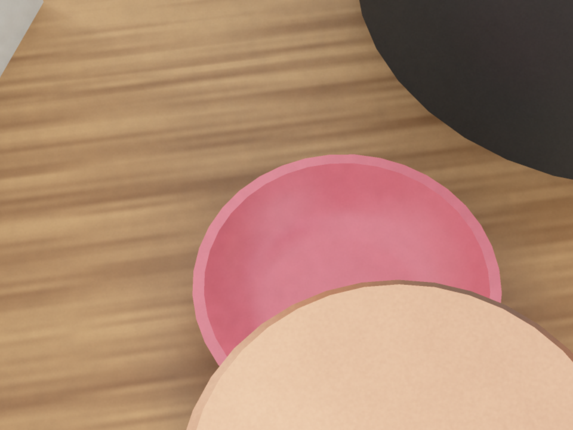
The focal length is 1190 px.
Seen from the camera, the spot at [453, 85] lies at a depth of 342 mm.
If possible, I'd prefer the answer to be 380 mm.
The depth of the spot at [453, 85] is 342 mm.
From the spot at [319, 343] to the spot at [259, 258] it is 124 mm.
